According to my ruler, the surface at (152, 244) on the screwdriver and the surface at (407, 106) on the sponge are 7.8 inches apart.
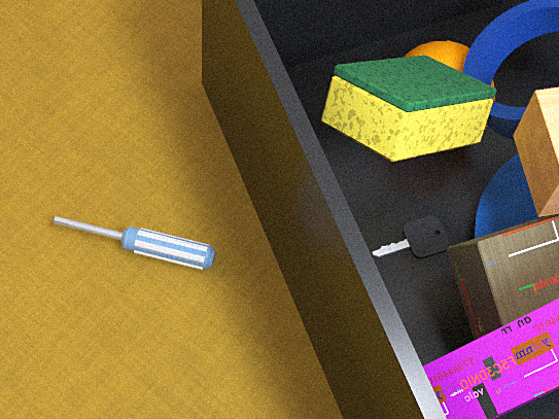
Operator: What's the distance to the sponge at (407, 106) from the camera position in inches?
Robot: 22.4 inches
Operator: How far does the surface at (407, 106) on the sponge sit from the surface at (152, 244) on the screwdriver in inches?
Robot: 7.8 inches
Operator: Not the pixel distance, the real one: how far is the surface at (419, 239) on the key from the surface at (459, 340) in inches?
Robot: 2.8 inches
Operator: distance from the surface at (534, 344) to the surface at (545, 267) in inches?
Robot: 4.1 inches
